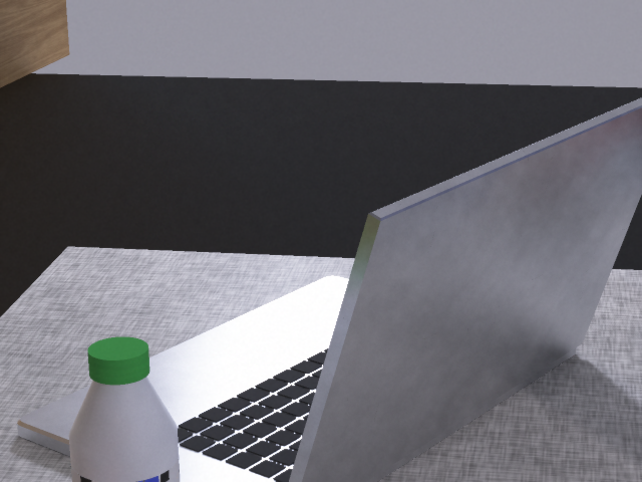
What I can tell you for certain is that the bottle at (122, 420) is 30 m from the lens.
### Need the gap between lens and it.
Roughly 29.9 in. The 30 m figure must have the wrong number or unit.

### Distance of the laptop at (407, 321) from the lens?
33.9 in

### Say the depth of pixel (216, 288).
49.8 in

